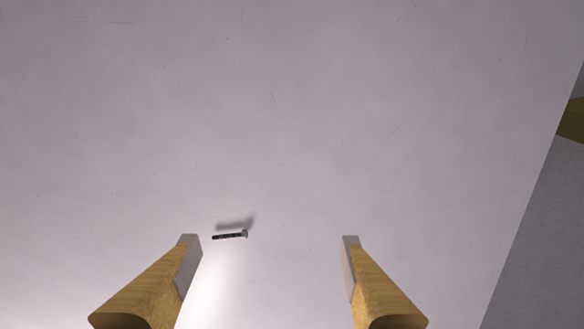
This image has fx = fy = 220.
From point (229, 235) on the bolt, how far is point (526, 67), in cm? 28.5
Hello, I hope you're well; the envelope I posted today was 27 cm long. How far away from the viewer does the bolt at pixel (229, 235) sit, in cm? 23.6
